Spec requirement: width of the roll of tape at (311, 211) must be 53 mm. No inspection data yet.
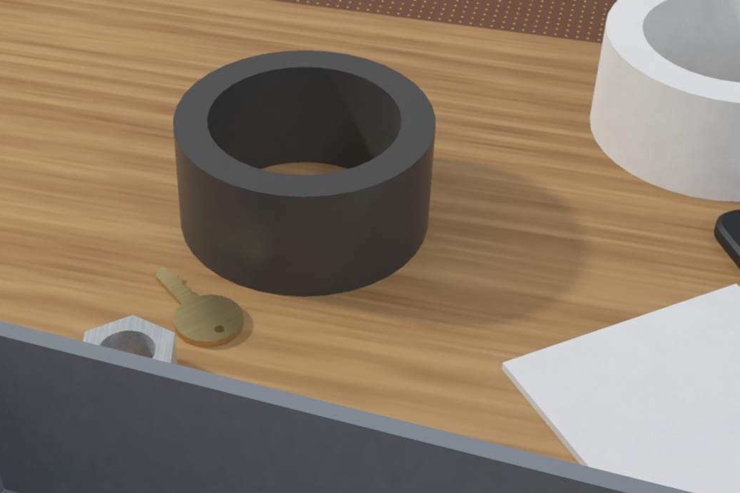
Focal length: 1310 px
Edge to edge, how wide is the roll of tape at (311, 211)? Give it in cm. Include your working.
Depth: about 50.3 cm
Opposite edges: (177, 173), (431, 173)
Apparent span = 431 - 177 = 254 px
Physical span = depth * apparent span / focal length = 50.3 * 254 / 1310 = 9.8 cm
